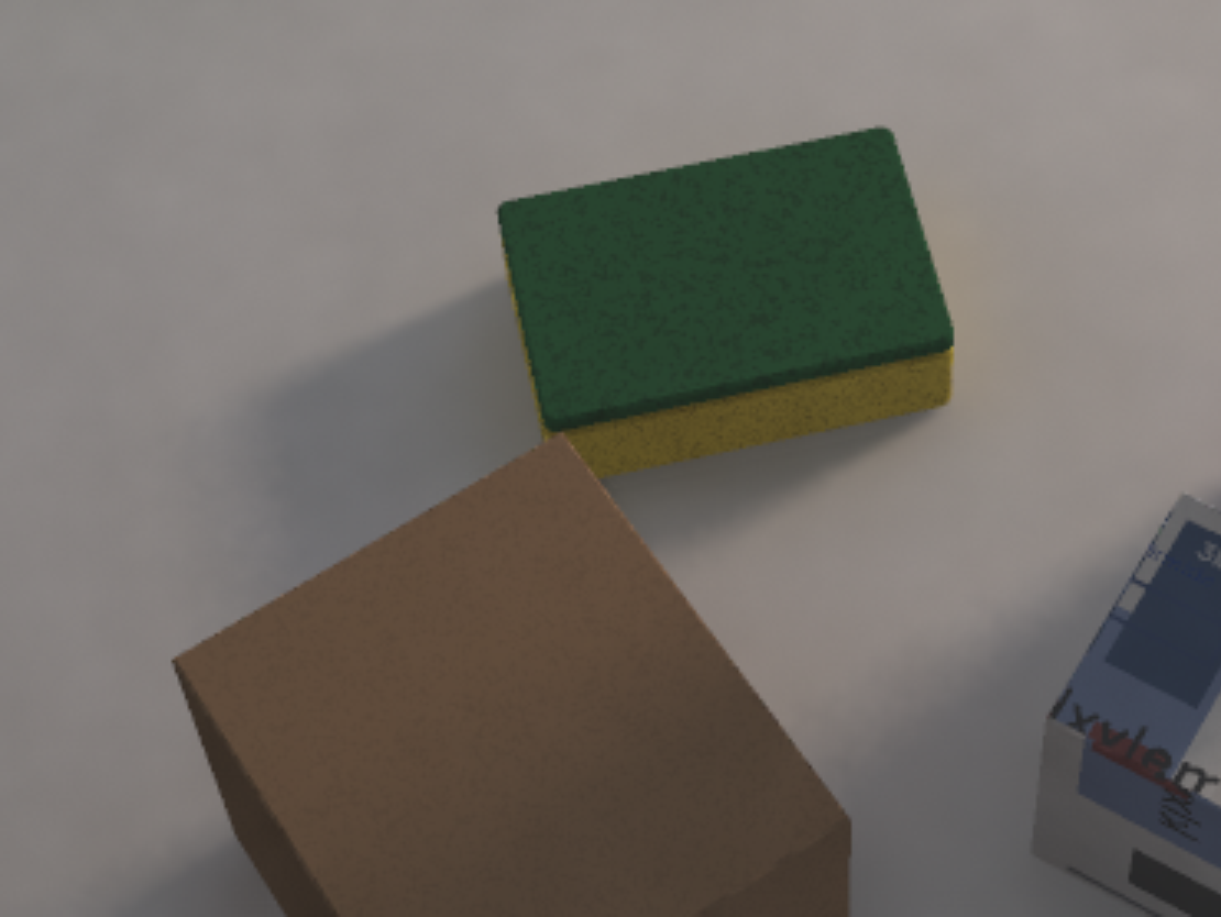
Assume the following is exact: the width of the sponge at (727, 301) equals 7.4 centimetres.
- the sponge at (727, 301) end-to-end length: 10.4 centimetres
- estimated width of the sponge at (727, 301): 7.4 centimetres
